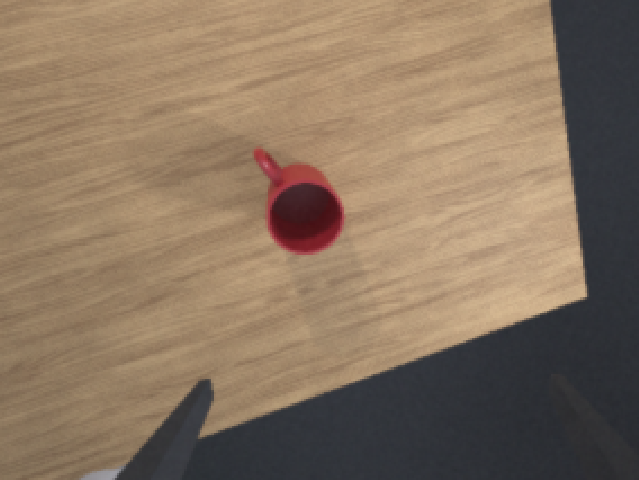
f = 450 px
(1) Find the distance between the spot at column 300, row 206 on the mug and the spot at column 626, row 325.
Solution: 158 cm
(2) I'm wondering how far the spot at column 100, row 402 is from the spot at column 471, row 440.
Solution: 144 cm
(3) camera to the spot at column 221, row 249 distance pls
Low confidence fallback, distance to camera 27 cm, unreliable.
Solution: 51 cm
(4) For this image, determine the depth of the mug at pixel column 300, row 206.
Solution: 50 cm
